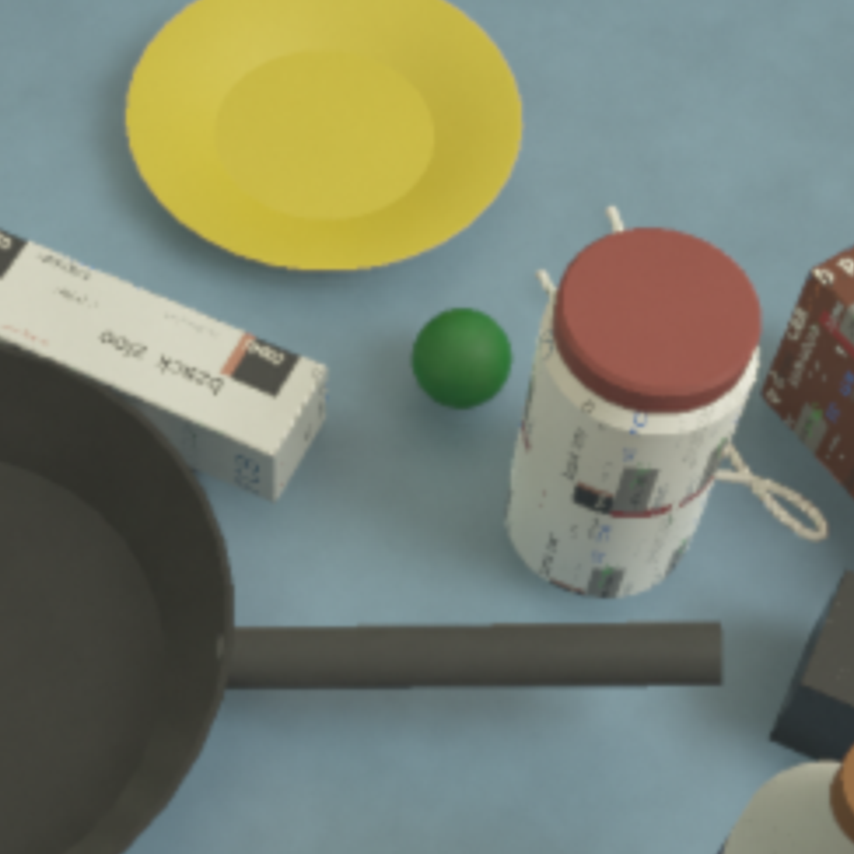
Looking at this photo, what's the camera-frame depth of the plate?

The depth is 803 millimetres.

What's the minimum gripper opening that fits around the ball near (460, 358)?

I'd say 37 millimetres.

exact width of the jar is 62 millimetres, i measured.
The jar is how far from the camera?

That's 535 millimetres.

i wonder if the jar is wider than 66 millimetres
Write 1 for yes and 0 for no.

0

